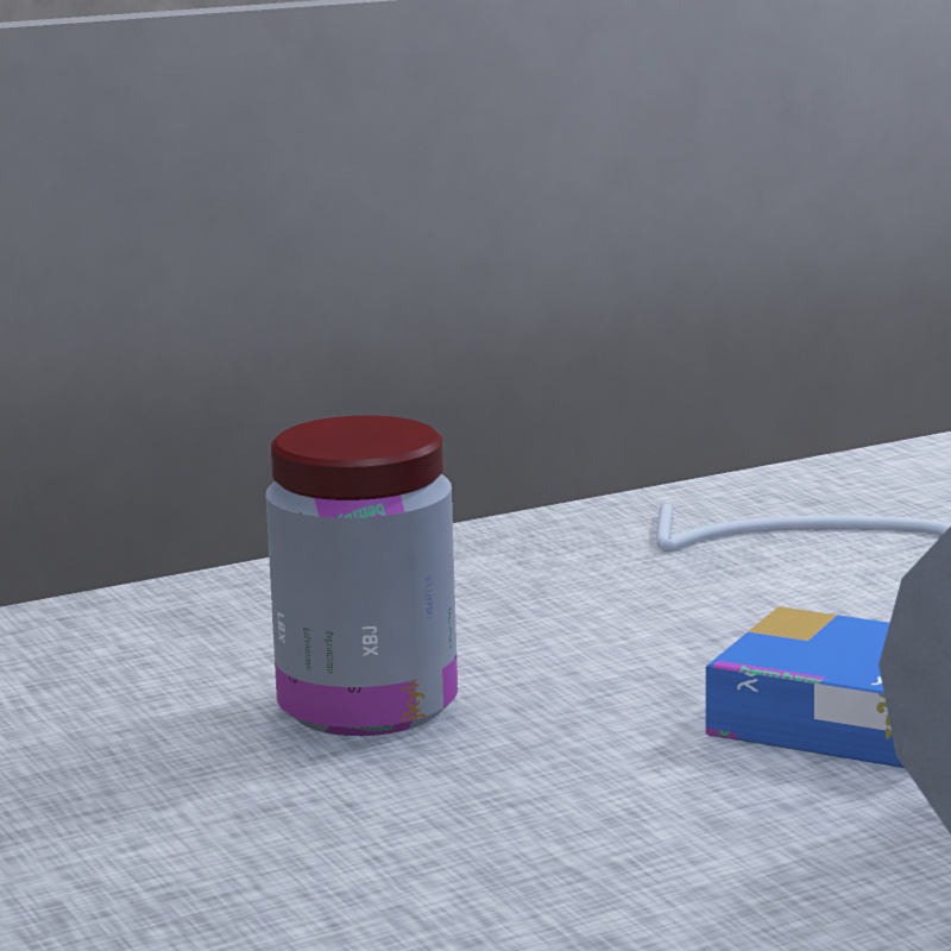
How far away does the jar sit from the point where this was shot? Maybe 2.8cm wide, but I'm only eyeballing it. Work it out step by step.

Actual size ≈ 6.6 cm
Opposite edges: (270, 579), (453, 571)
Size in the image = √((453 - 270)² + (579 - 571)²) = 183 px
Focal length ≈ 2670 px
Distance = focal length × actual size / size in the image = 2670 × 6.6 / 183 = 96.3 cm
